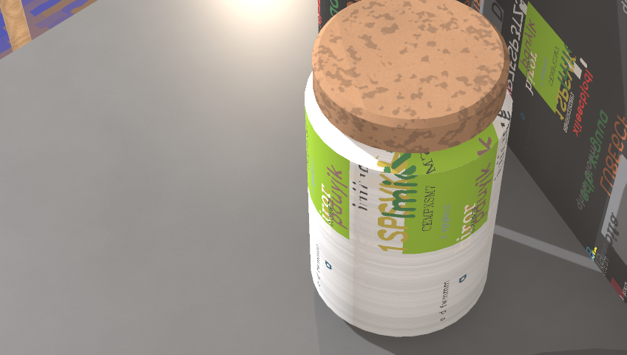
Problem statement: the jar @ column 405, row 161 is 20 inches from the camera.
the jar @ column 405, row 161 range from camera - 20 inches
